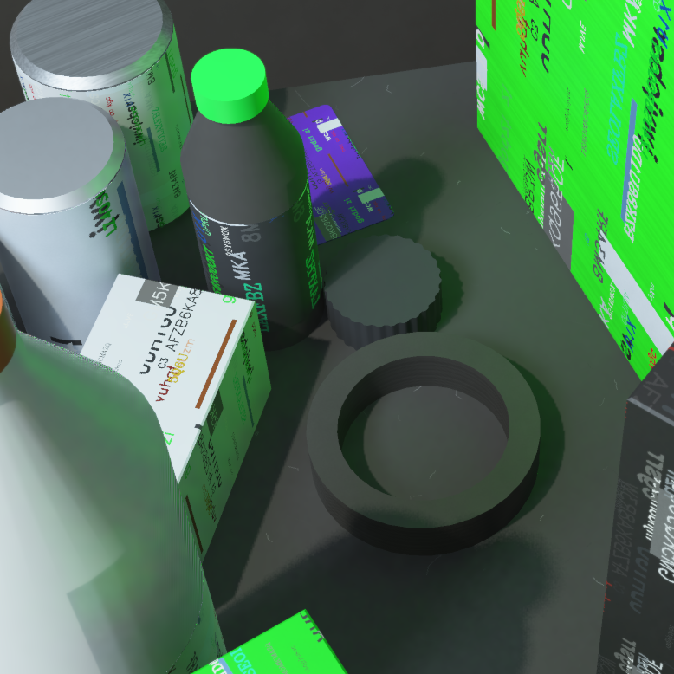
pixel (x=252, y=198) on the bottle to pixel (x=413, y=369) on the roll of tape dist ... 117 mm
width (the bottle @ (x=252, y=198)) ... 52 mm
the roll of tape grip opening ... 101 mm
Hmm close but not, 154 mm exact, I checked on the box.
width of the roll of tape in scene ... 154 mm
